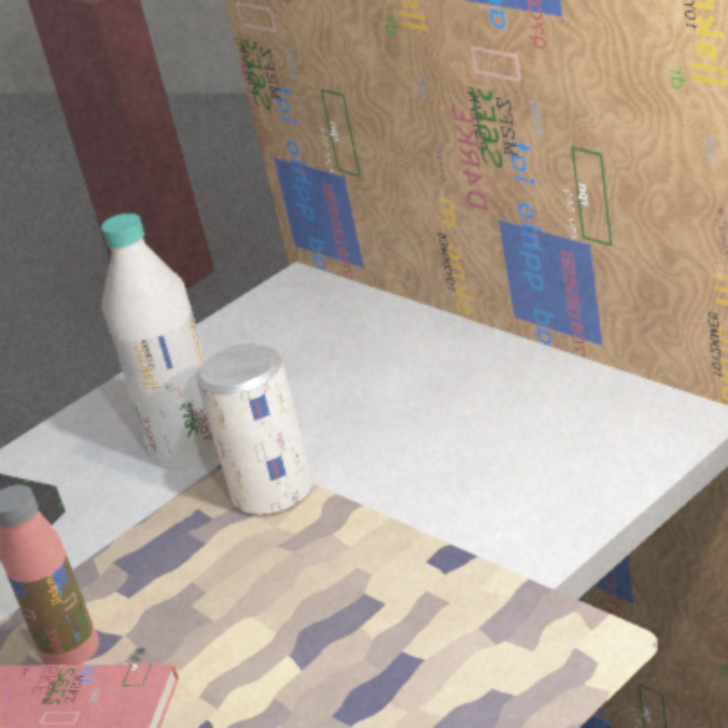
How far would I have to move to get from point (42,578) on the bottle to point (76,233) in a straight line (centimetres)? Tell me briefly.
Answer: Measured in 3D, the distance from point (42,578) on the bottle to point (76,233) is 290 centimeters.
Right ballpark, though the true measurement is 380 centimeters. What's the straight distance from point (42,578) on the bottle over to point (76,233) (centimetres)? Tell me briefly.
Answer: The straight-line distance between point (42,578) on the bottle and point (76,233) is 380 centimeters.
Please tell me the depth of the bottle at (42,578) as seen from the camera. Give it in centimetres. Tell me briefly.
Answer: The distance from the camera to the bottle at (42,578) is 147 centimeters.
